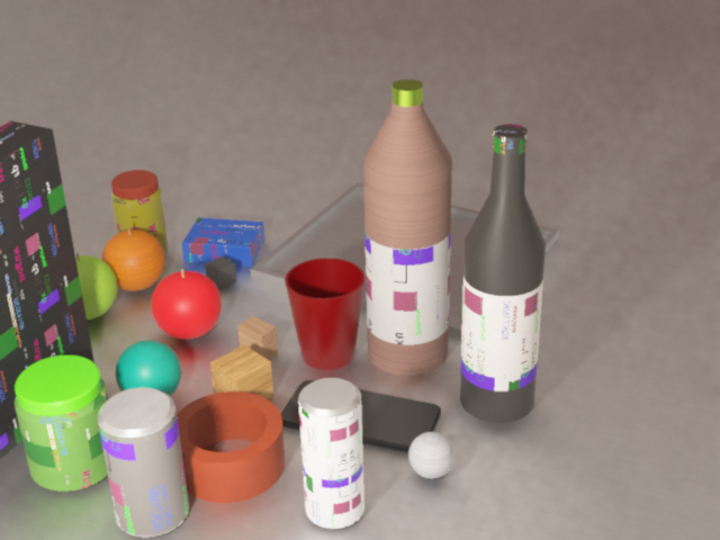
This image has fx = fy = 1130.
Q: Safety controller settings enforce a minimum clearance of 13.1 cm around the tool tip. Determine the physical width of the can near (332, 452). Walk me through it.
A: Distance from the camera: about 97.3 cm
Edge pixels: (303, 454), (361, 452)
Size in the image = sqrt((361 - 303)^2 + (454 - 452)^2) = 58 px
Real size = distance from the camera * size in the image / focal length = 97.3 * 58 / 1130 = 5.0 cm
